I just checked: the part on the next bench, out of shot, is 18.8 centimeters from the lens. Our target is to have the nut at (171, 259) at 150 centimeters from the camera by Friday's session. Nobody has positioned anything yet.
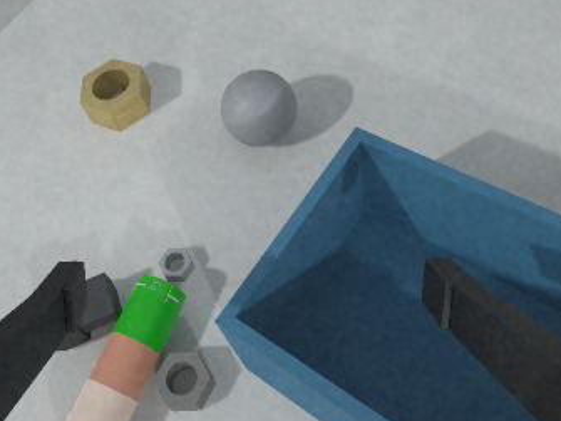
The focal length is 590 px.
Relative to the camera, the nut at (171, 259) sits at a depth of 25.8 centimeters.
